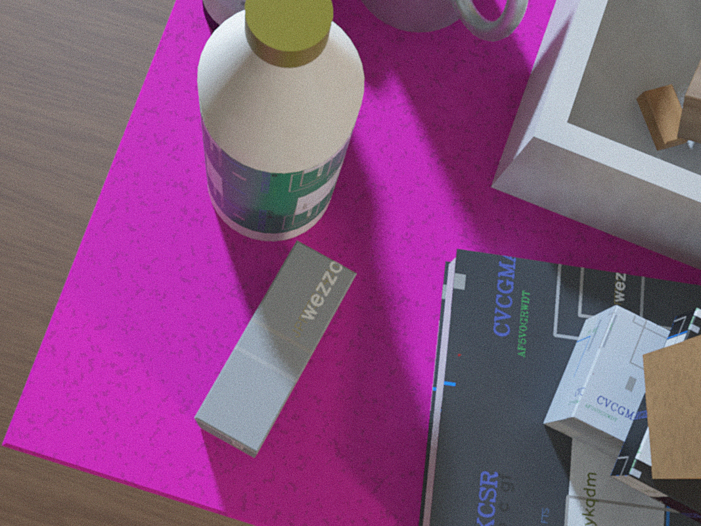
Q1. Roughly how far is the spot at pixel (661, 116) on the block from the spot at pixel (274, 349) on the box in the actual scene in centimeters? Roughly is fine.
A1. Just about 25 cm.

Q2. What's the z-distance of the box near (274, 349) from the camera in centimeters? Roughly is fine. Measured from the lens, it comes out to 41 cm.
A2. The camera is 41 cm from the box near (274, 349).

